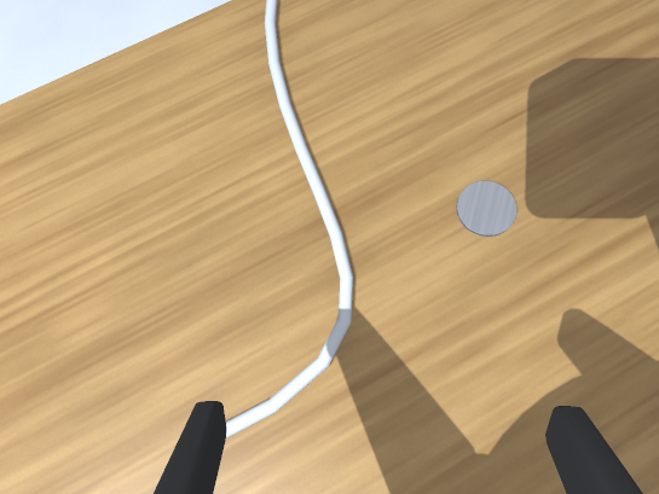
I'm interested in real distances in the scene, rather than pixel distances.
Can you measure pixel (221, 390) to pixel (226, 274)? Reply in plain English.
Somewhere around 42 millimeters.

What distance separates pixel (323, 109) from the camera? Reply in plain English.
About 208 millimeters.

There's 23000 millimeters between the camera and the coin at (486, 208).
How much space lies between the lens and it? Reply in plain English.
Roughly 189 millimeters. The 23000 millimeters figure must have the wrong number or unit.

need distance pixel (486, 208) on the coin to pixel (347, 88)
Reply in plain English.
77 millimeters

